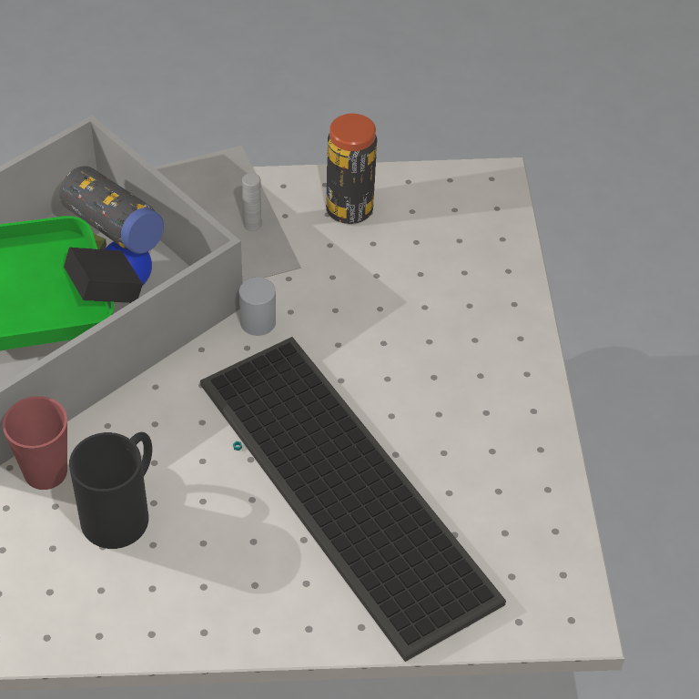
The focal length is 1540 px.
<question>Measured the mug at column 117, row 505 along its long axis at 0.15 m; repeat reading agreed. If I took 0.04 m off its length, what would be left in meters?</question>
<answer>0.11 m</answer>
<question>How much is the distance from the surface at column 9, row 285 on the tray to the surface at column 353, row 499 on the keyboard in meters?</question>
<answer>0.55 m</answer>
